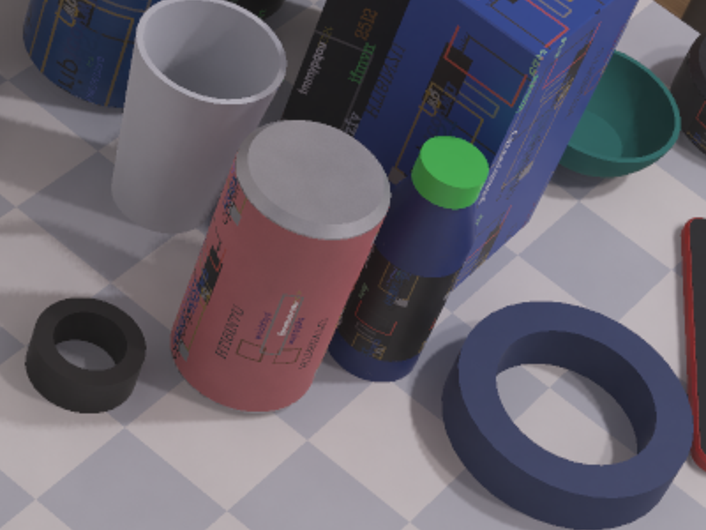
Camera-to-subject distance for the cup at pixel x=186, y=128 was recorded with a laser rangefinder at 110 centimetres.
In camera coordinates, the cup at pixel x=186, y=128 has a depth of 110 centimetres.
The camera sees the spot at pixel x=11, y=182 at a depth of 115.2 centimetres.
